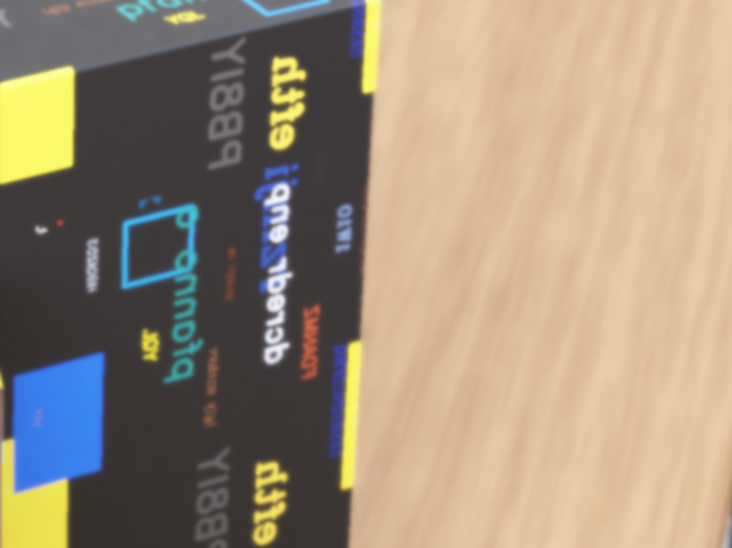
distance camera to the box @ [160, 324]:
89.3 centimetres
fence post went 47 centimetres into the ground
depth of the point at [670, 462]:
106.2 centimetres
